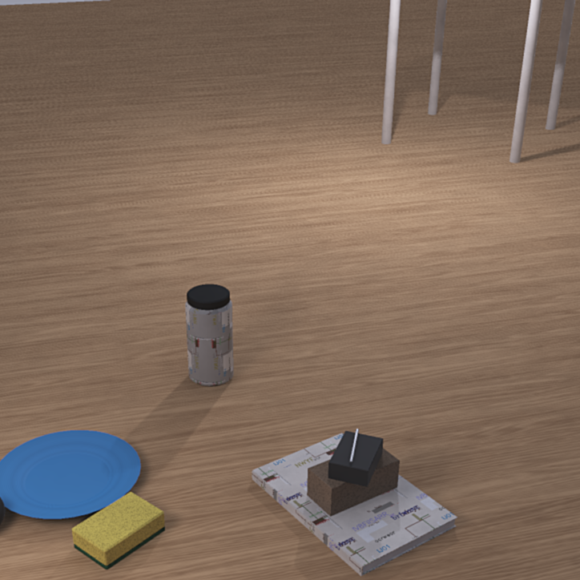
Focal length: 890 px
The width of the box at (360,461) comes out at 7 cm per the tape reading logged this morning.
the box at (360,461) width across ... 7 cm
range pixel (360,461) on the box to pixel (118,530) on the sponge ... 39 cm
